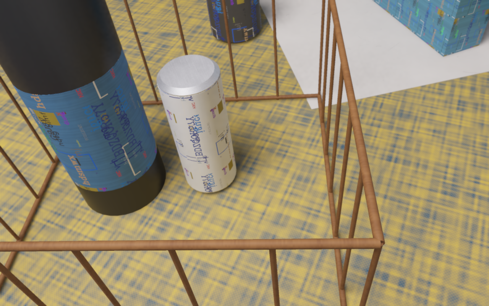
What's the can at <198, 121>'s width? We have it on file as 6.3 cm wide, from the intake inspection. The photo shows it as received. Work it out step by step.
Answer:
Physical size = 6.3 cm (given)
So the width is 6.3 cm.
